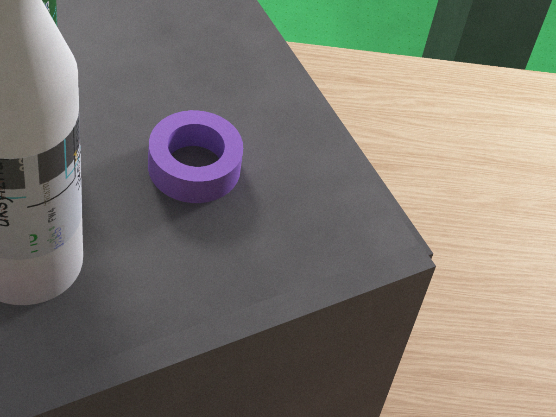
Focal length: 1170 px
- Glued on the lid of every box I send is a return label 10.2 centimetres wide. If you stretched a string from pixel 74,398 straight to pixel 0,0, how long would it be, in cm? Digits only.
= 20.6
